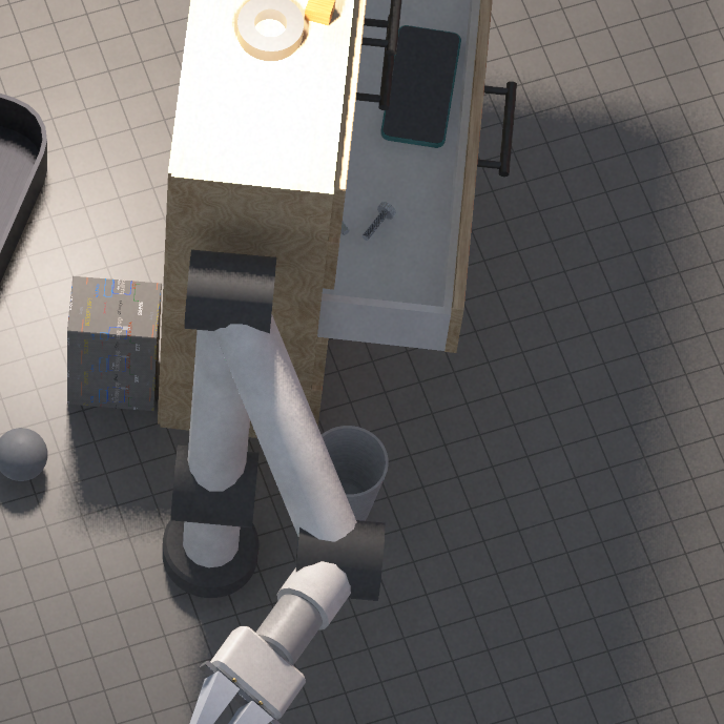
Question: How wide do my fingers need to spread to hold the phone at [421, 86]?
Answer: About 0.06 m across.

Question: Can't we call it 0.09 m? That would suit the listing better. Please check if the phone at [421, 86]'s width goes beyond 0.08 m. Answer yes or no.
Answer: no

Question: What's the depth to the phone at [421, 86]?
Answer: 4.49 m, roughly.

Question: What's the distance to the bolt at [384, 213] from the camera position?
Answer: Depth: 4.41 m.

